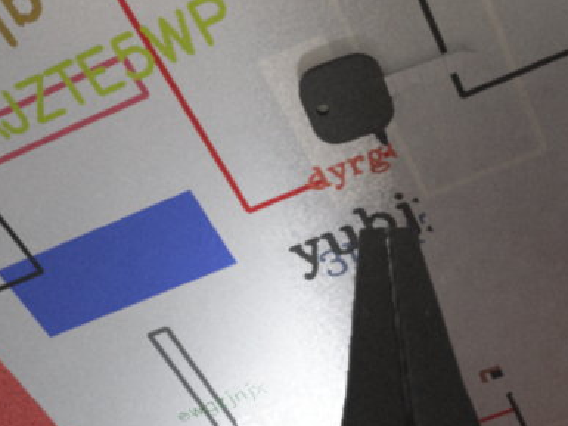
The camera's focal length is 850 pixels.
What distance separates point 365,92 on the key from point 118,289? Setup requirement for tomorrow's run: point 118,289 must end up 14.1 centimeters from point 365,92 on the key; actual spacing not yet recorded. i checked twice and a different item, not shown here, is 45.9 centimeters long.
~11.8 centimeters.

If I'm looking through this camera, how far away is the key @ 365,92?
~26.5 centimeters.

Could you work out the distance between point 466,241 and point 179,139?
~10.6 centimeters.

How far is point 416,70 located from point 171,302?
~12.6 centimeters.

